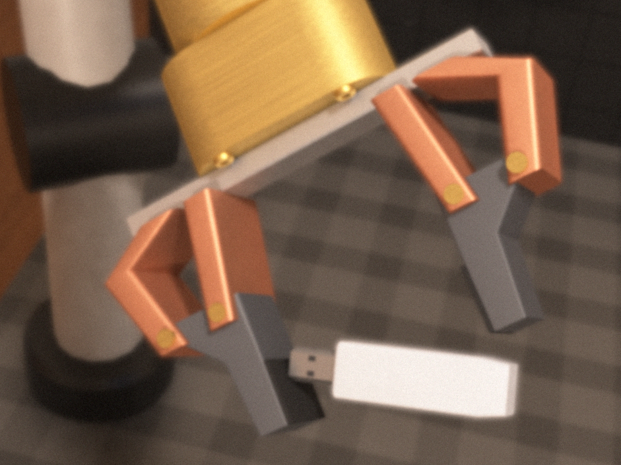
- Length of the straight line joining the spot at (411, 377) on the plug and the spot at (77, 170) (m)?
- about 0.307 m
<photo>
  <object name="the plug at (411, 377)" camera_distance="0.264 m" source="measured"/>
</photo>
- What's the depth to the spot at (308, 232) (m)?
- about 0.831 m
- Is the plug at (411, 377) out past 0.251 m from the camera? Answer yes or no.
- yes
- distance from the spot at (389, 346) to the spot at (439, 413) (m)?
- about 0.452 m
